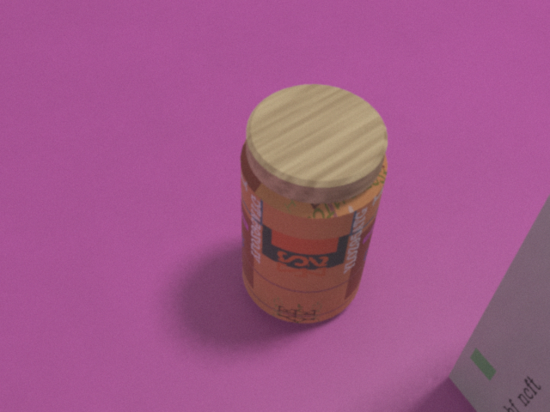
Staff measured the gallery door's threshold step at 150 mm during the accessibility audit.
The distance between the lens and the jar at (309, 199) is 292 mm.
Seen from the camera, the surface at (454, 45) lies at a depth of 534 mm.
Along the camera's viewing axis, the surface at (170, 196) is 434 mm out.
